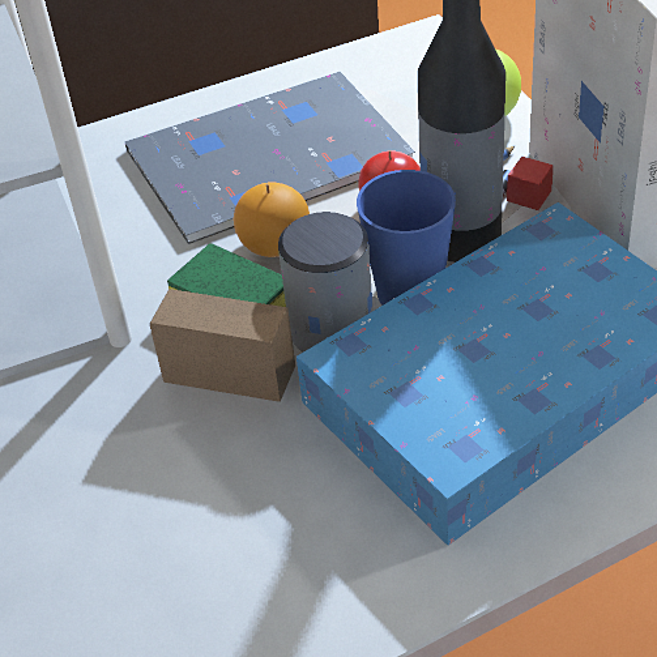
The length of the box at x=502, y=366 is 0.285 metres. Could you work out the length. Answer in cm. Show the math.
Real size = 28.5 cm, as given
So the length is 28.5 cm.
